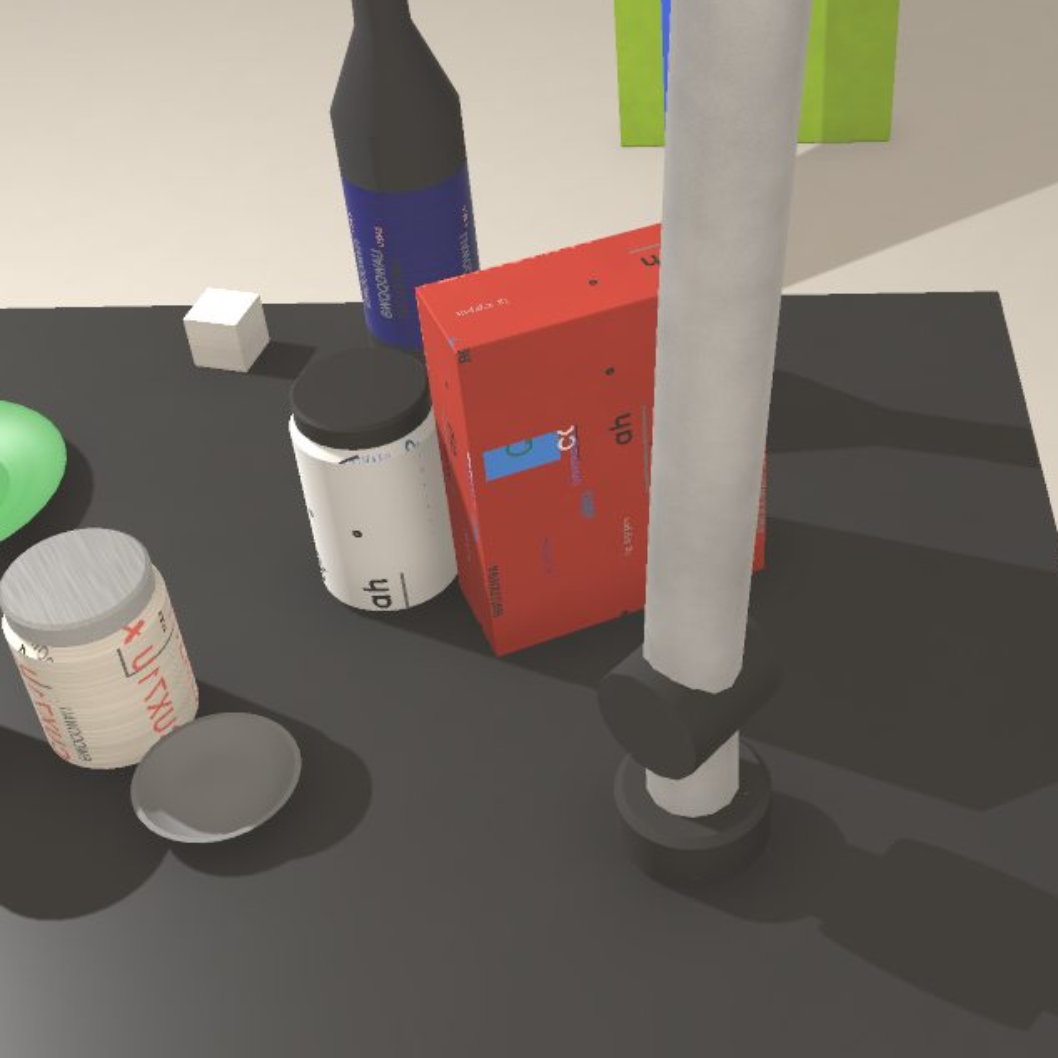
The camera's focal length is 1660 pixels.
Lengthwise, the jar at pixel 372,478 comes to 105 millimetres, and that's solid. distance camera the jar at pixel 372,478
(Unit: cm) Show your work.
True size = 10.5 cm (from the question)
Edge pixels: (350, 349), (390, 610)
Apparent size = sqrt((390 - 350)^2 + (610 - 349)^2) = 264 px
Distance = focal length * true size / apparent size = 1660 * 10.5 / 264 = 66.0 cm
